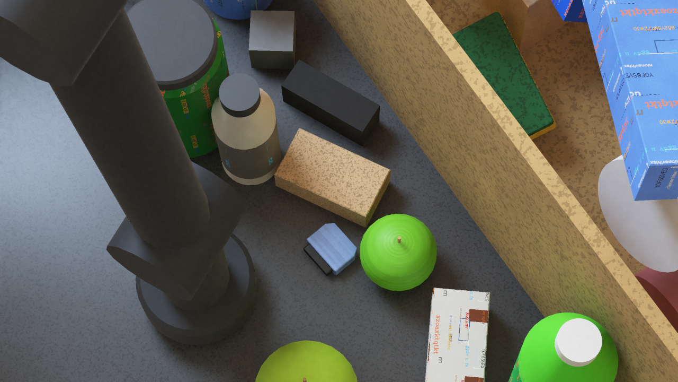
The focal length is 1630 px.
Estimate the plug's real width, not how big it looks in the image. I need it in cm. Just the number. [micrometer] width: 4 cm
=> 4
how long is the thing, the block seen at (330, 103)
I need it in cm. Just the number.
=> 9
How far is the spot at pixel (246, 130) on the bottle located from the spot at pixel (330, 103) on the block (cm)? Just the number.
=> 12
